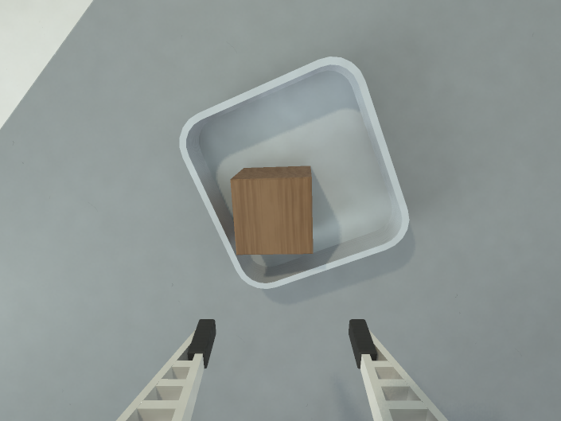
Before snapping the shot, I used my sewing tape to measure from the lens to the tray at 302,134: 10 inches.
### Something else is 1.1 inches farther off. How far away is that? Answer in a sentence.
That comes to 11.1 inches.

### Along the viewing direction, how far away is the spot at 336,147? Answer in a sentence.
It's 10 inches away.

